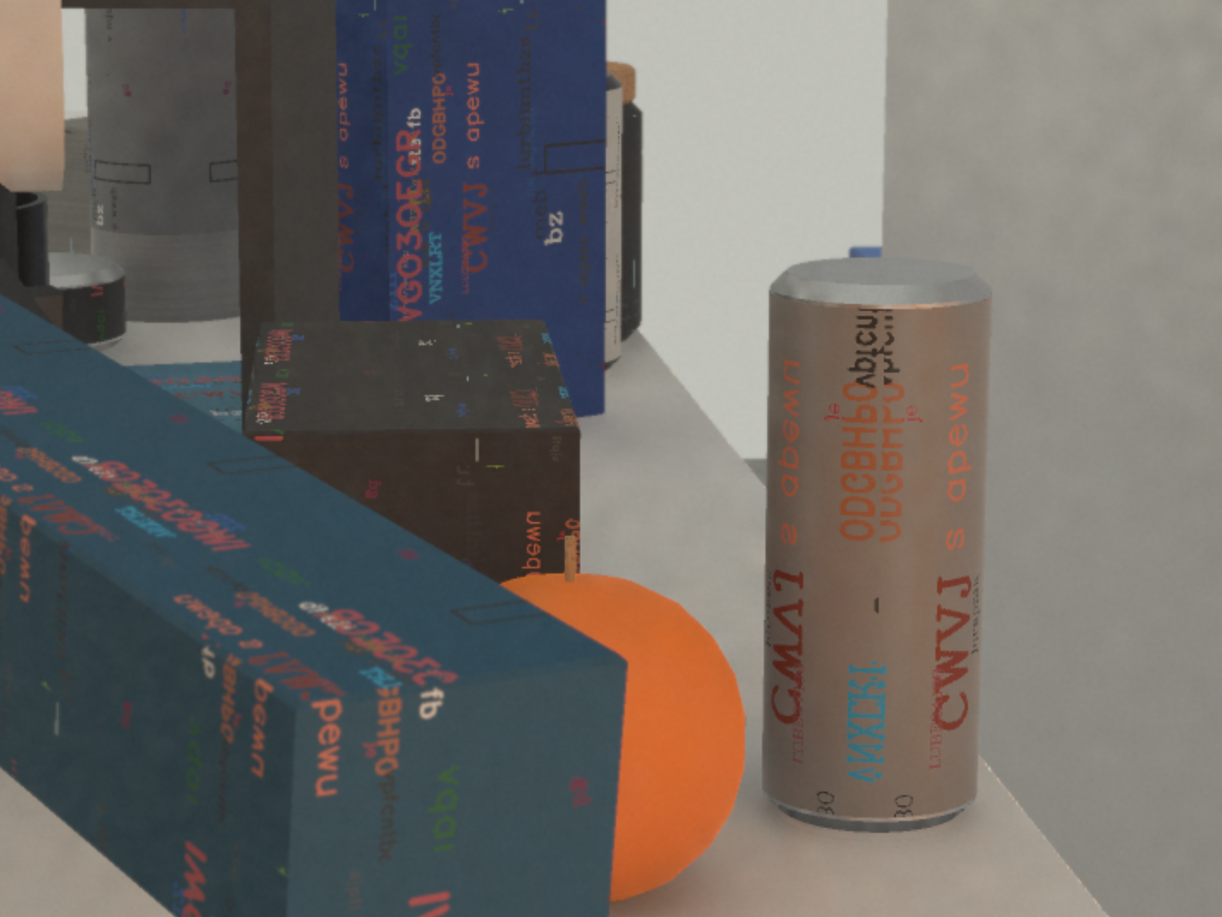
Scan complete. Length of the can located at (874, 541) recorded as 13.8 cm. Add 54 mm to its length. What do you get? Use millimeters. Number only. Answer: 192
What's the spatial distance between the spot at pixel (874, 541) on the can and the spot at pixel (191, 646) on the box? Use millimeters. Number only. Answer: 440
